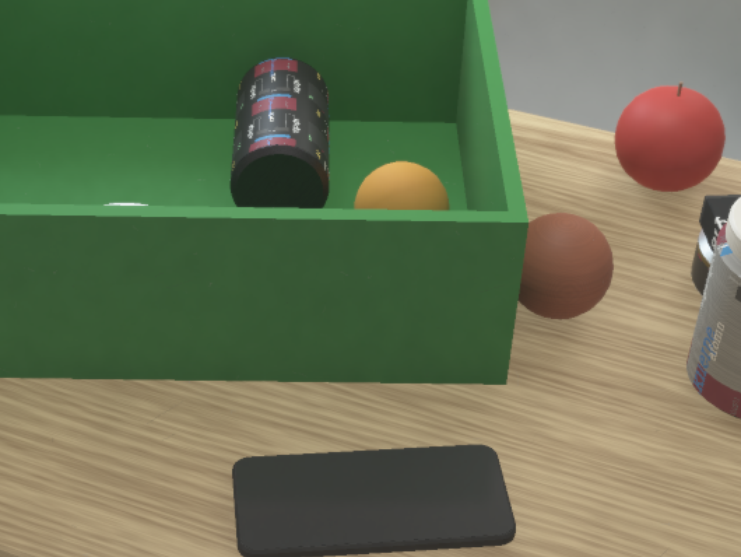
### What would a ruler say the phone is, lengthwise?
14.9 cm

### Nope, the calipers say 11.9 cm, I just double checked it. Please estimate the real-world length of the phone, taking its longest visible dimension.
11.9 cm

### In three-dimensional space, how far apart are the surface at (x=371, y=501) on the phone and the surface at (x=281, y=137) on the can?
22.4 cm

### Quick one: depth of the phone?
63.3 cm

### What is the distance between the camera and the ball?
70.4 cm

